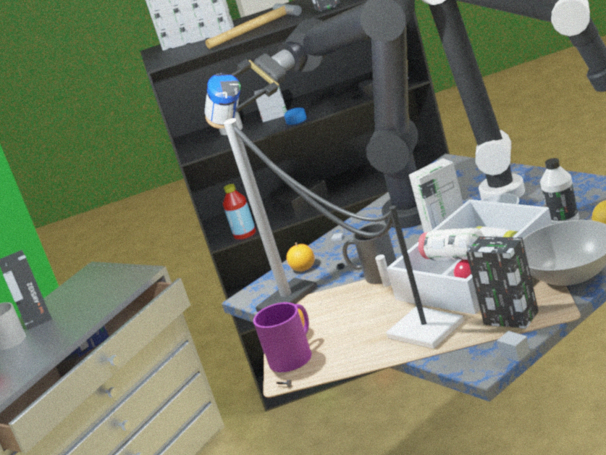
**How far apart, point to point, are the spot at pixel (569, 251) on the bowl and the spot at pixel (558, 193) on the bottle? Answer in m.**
0.16 m

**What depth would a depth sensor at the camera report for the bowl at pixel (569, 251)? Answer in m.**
2.35 m

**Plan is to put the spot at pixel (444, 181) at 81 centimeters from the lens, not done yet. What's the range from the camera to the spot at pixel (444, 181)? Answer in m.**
2.53 m

